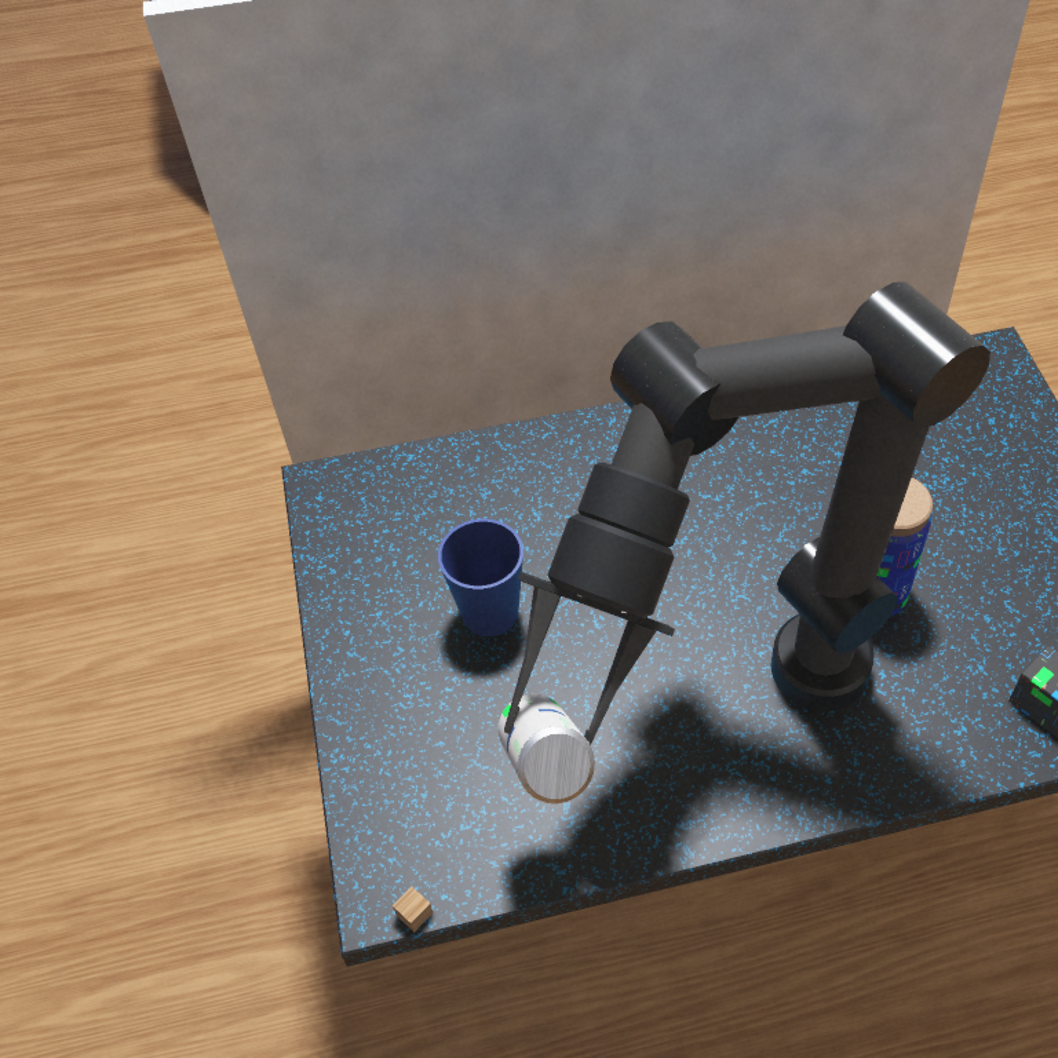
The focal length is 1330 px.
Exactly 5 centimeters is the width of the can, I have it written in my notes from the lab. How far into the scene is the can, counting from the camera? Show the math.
Physical size ≈ 5.0 cm (your figure)
Edge pixels: (512, 765), (579, 731)
Size in the image = √((579 − 512)² + (765 − 731)²) = 75 px
Depth = focal length × physical size / size in the image = 1330 × 5.0 / 75 = 88.7 cm
